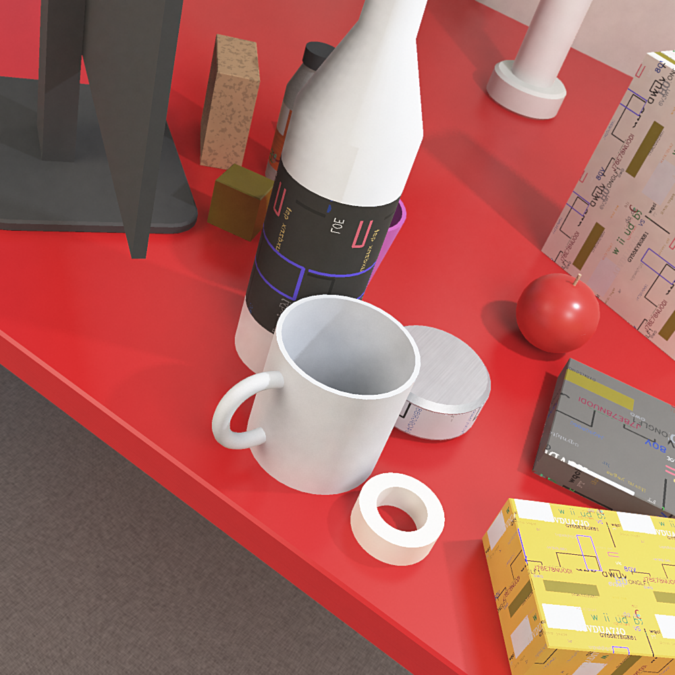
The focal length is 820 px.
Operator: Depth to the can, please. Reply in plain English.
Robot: Close to 0.548 metres.
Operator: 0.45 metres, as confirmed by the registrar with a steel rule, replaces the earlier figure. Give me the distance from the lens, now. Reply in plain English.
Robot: Using the given value, 0.45 metres.
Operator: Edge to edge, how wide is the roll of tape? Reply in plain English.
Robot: 0.042 metres wide.
